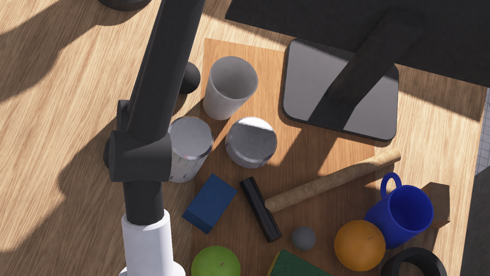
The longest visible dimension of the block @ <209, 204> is 0.08 m.
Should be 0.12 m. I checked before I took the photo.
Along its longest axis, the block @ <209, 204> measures 0.12 m.
